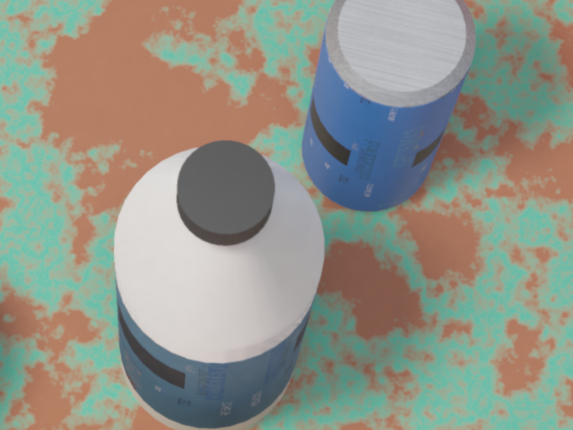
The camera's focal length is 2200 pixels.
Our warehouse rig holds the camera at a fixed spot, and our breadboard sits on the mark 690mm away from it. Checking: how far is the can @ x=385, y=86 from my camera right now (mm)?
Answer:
764
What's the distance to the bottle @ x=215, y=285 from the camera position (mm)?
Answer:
698
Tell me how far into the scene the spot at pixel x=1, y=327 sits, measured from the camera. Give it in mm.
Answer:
868
